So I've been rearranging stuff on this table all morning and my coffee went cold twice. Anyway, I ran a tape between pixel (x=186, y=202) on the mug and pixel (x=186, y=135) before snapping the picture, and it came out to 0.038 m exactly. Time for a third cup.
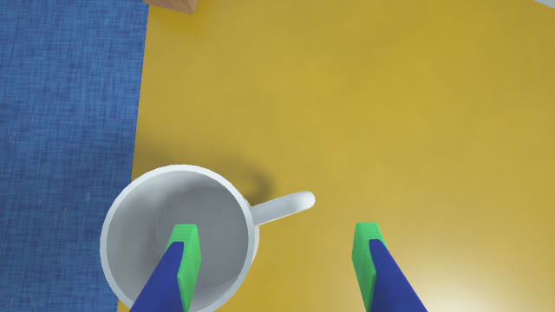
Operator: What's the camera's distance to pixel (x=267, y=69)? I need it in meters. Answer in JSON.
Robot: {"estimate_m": 0.209}
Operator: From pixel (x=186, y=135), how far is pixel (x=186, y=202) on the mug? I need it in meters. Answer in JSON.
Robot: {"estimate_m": 0.038}
